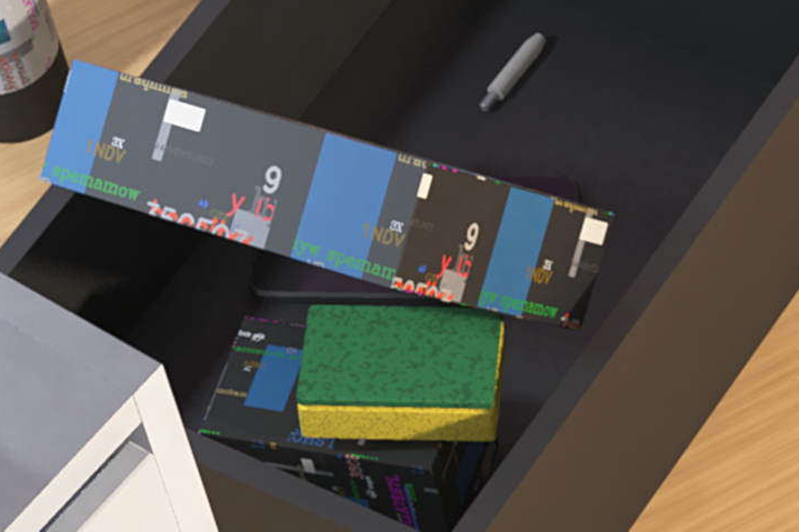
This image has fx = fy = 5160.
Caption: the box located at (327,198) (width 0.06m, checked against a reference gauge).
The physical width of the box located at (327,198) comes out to 0.06m.
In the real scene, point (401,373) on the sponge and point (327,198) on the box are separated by 0.13m, point to point.
